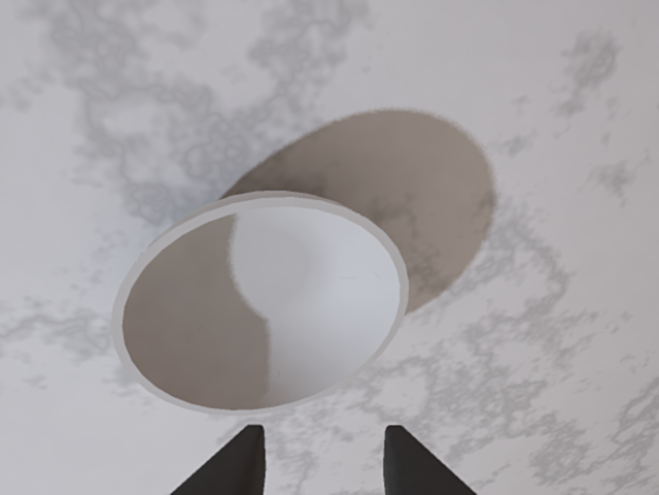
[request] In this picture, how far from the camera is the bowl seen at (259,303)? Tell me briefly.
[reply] 202 mm.
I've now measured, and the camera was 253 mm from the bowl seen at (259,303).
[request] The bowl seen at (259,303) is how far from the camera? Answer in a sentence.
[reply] That's 253 mm.
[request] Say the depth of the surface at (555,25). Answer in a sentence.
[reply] It's 210 mm away.
